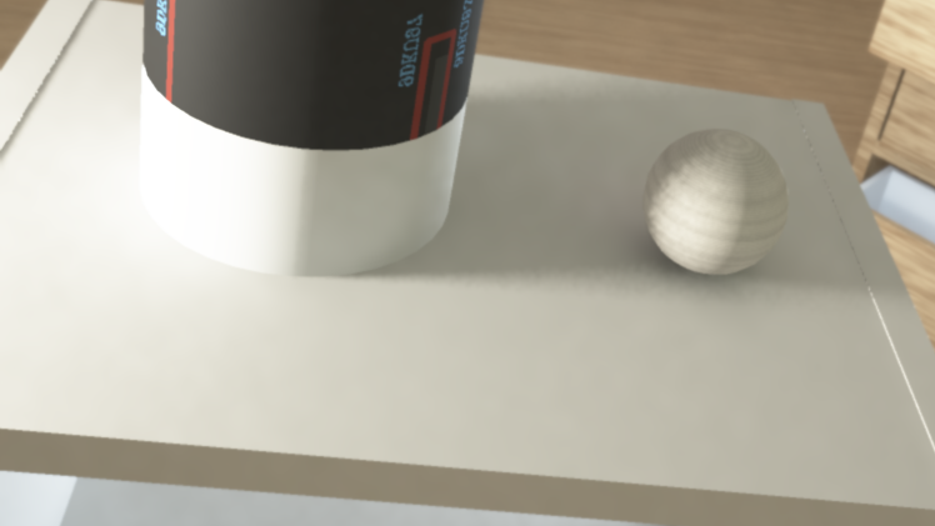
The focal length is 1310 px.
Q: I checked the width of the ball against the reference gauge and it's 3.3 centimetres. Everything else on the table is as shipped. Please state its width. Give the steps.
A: True size = 3.3 cm (as stated)
There's nothing to calculate: the width is 3.3 cm.
